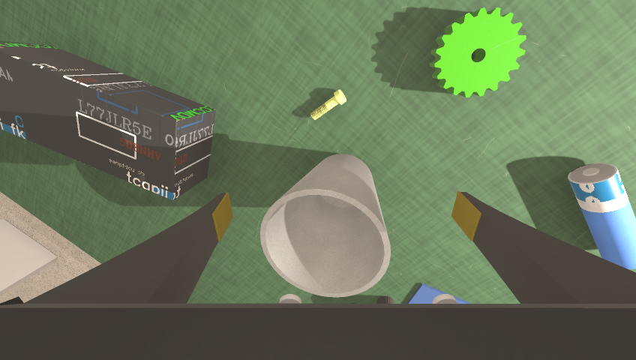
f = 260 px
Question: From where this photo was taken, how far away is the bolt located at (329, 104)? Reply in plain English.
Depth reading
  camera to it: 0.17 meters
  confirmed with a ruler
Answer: That's given as 0.17 meters.

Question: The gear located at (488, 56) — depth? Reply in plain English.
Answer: The depth is 0.134 meters.

